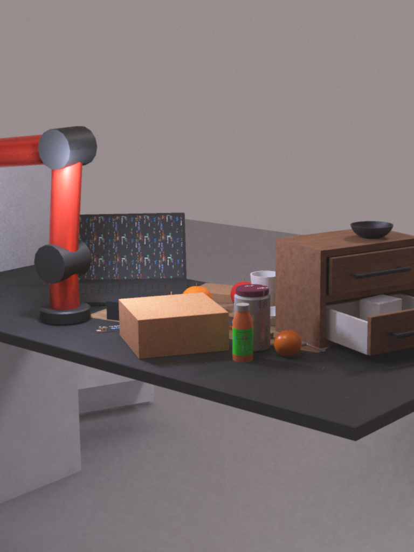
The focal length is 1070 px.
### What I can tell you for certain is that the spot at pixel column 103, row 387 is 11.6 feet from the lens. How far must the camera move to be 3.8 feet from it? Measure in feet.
7.8 feet

